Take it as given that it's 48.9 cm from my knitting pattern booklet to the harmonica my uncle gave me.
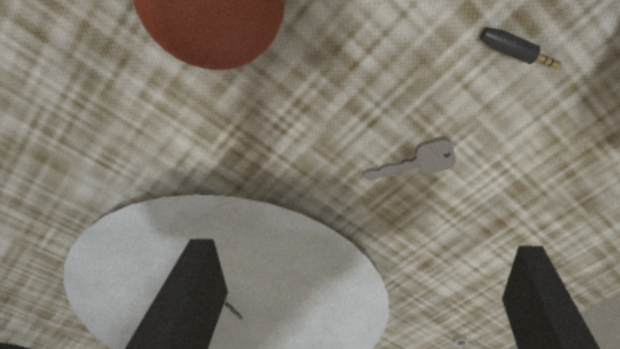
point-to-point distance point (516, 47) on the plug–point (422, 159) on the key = 7.2 cm
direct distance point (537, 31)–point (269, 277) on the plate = 21.7 cm
